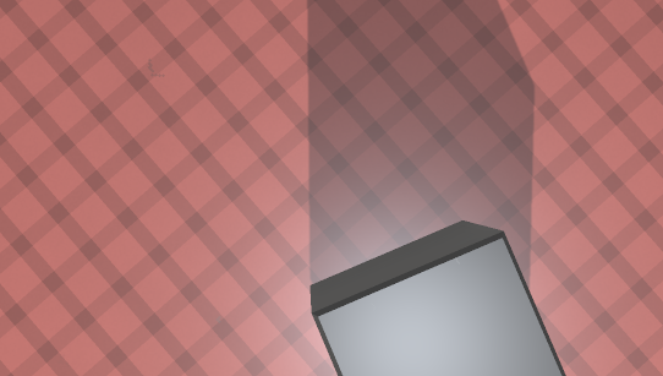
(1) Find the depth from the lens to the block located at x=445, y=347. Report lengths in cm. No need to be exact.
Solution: Measured from the camera, the block located at x=445, y=347 is 17 cm away.
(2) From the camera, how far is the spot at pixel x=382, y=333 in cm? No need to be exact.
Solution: The spot at pixel x=382, y=333 sits 17 cm from the camera.
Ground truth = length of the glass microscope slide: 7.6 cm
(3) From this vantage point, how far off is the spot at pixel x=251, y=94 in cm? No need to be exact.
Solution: In camera coordinates, the spot at pixel x=251, y=94 has a depth of 22 cm.
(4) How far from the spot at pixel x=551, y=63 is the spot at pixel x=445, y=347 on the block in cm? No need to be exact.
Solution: The spot at pixel x=445, y=347 on the block and the spot at pixel x=551, y=63 are 9 cm apart.
